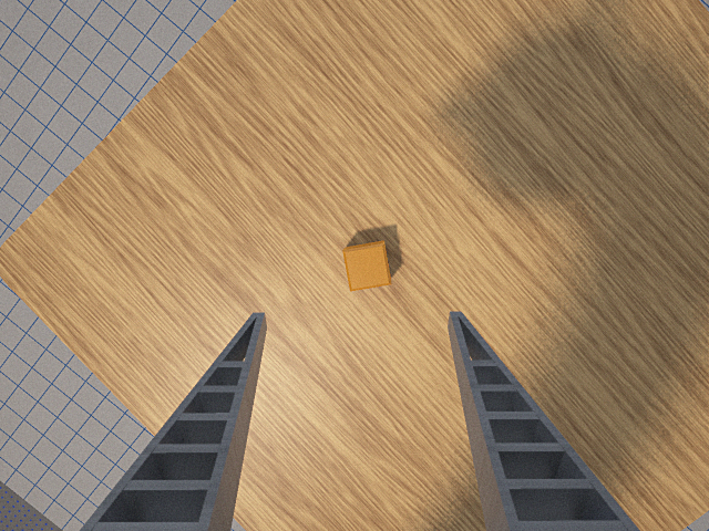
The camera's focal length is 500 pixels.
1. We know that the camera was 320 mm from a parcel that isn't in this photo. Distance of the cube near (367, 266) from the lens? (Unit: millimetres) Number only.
288
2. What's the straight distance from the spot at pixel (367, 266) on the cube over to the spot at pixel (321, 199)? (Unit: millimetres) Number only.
54
